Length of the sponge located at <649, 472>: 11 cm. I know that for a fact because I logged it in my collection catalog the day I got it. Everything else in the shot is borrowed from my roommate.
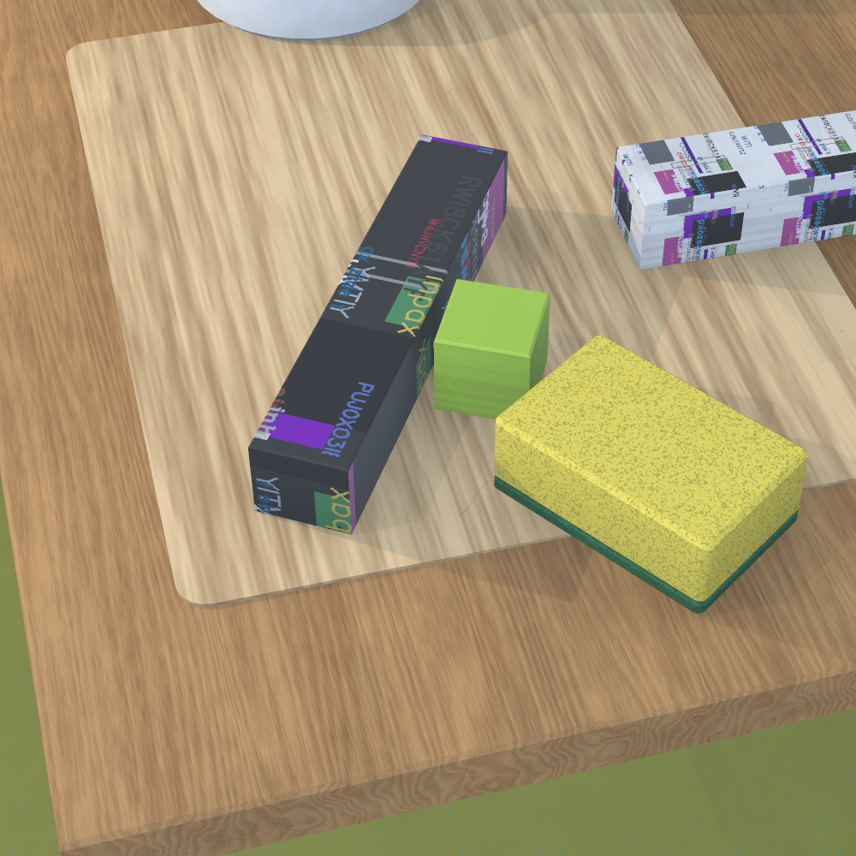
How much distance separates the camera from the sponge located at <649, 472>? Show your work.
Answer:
Physical size = 11.0 cm, as given
Edge pixels: (528, 392), (771, 545)
Size in the image = sqrt((771 - 528)^2 + (545 - 392)^2) = 287 px
Focal length: about 1970 px
Distance from the camera = focal length * physical size / size in the image = 1970 * 11.0 / 287 = 75.5 cm
